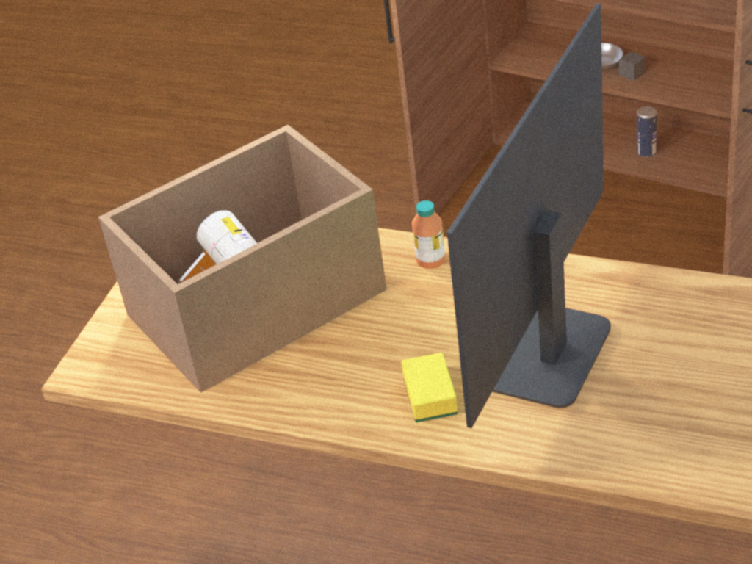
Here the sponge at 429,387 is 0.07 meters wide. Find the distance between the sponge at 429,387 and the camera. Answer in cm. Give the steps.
True size ≈ 7.0 cm (given)
Opposite edges: (407, 391), (452, 383)
Apparent size = √((452 − 407)² + (391 − 383)²) = 46 px
Focal length ≈ 1490 px
Depth = focal length × true size ÷ apparent size = 1490 × 7.0 ÷ 46 = 226.7 cm
